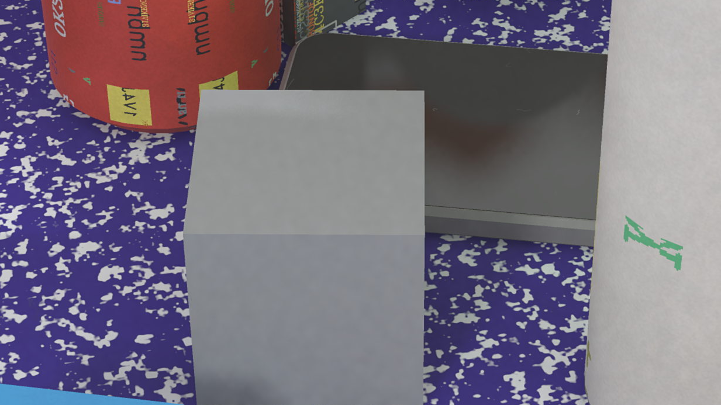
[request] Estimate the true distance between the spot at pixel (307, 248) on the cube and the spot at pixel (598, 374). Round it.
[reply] 7 centimeters
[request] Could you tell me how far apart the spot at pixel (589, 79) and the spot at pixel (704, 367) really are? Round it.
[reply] 14 centimeters
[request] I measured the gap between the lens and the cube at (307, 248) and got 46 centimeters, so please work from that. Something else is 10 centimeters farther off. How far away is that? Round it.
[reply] 56 centimeters
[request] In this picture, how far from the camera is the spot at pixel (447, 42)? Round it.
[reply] 58 centimeters
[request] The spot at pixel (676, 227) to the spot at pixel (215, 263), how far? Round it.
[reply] 10 centimeters
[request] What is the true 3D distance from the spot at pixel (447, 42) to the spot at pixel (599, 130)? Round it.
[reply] 5 centimeters
